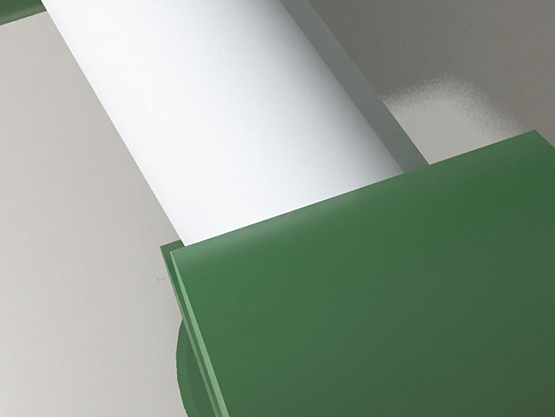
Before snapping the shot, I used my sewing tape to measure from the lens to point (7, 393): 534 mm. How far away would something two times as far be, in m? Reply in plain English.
That comes to 1.068 m.
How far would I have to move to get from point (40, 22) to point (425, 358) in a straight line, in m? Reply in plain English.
From point (40, 22) to point (425, 358) it is 0.312 m.
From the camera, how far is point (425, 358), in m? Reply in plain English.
Point (425, 358) has a depth from the camera of 0.289 m.
